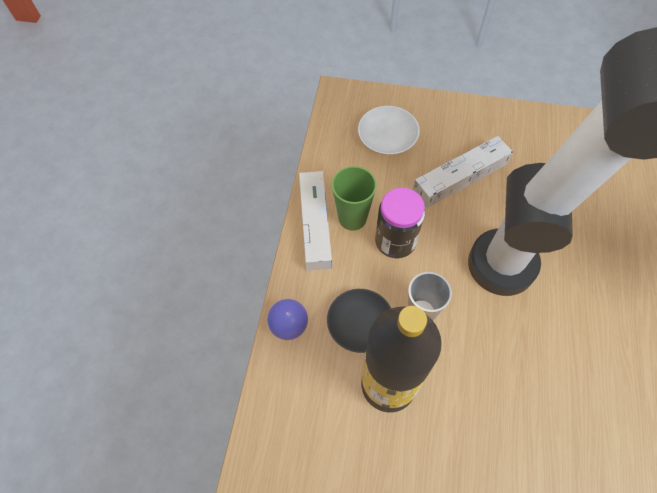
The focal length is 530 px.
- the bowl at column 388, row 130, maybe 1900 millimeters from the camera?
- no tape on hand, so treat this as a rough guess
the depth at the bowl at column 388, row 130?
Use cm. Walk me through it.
Actual size ≈ 12.1 cm
Opposite edges: (358, 130), (419, 130)
Size in pixels = 419 − 358 = 61 px
Depth = focal length × actual size ÷ size in pixels = 530 × 12.1 ÷ 61 = 105.1 cm
